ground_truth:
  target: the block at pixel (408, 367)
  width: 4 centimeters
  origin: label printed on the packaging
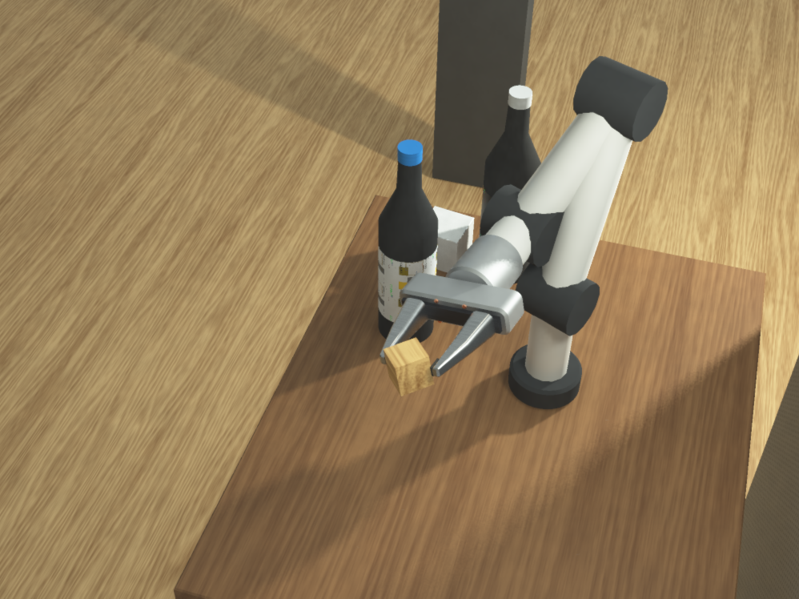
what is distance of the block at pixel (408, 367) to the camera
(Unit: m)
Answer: Depth: 1.063 m.
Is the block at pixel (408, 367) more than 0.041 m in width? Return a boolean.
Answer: False
